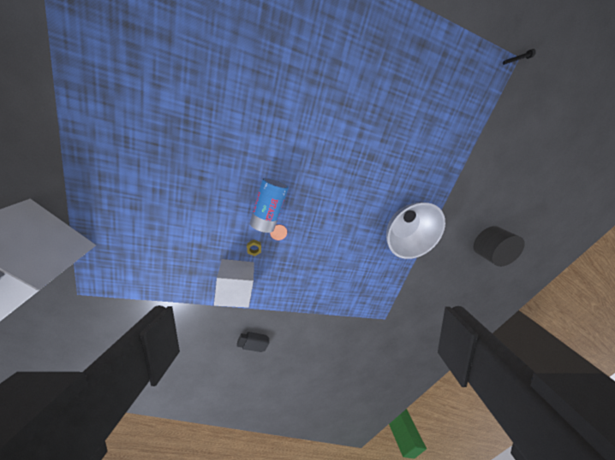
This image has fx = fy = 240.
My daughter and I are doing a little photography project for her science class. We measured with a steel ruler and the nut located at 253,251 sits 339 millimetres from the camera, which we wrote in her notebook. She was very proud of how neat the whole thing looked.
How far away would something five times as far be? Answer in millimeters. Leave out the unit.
1695
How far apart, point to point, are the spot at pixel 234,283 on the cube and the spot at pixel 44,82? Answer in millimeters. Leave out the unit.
274
